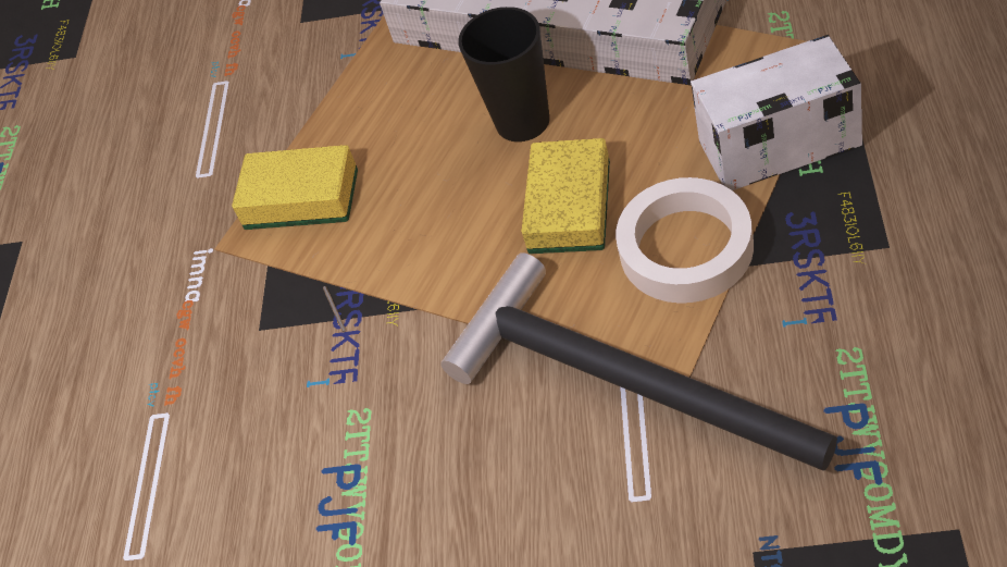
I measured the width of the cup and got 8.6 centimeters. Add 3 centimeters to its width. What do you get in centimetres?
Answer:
11.6 centimeters
